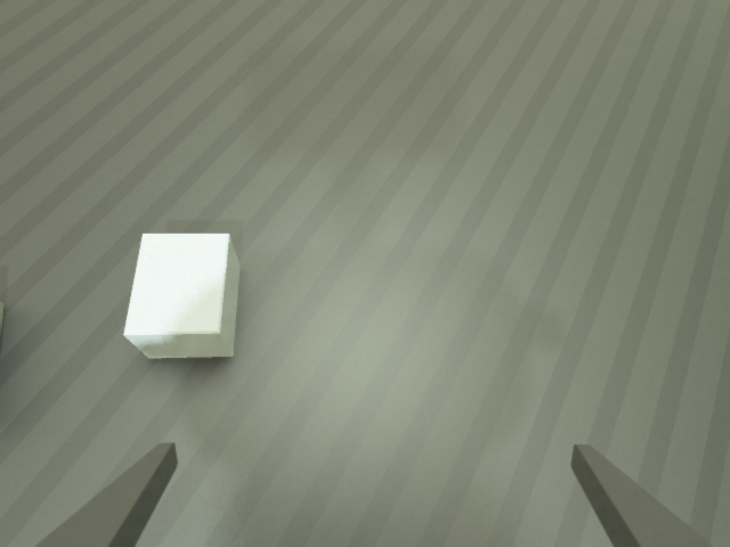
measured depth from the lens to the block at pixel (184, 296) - 6.7 inches
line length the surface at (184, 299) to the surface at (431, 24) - 8.9 inches
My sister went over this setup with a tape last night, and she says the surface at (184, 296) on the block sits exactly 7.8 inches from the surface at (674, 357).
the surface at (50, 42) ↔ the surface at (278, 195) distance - 6.3 inches
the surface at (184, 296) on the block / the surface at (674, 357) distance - 7.8 inches
